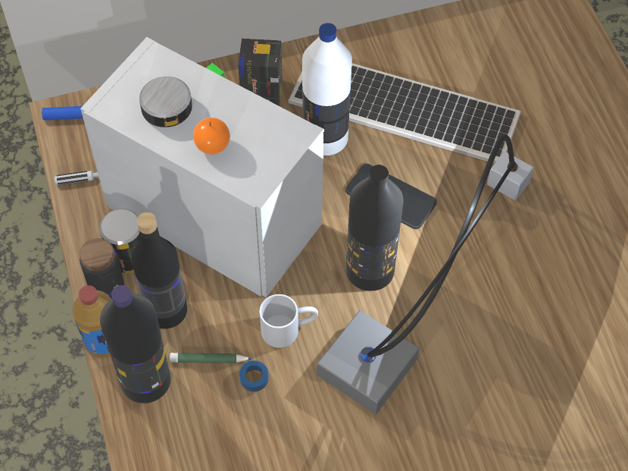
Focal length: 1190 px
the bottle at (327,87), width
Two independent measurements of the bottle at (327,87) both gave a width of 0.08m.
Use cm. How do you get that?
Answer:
True size ≈ 8.0 cm (from the question)
So the width is 8.0 cm.
